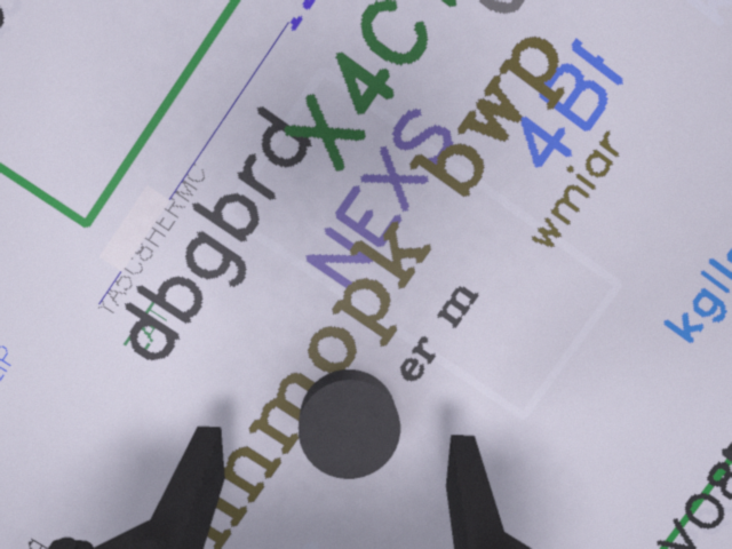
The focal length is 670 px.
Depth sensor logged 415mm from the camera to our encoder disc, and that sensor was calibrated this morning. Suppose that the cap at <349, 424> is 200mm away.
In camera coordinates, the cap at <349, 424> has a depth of 200mm.
